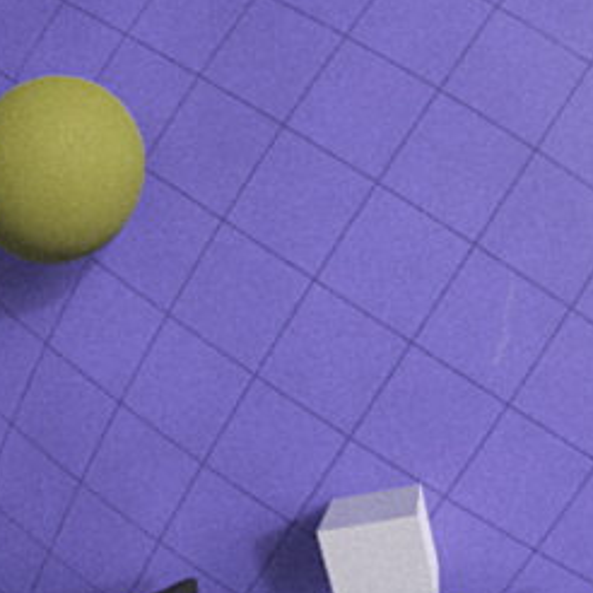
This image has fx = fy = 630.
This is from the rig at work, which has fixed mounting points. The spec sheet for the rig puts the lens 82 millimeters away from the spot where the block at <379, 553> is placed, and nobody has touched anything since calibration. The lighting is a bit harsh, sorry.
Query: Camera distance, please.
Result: 82 millimeters
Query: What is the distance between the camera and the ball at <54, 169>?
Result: 79 millimeters
